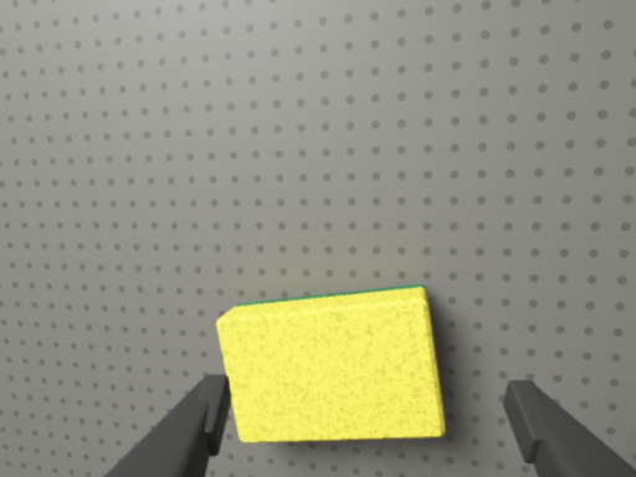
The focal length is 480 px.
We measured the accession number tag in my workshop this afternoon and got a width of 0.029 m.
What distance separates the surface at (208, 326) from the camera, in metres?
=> 0.29 m
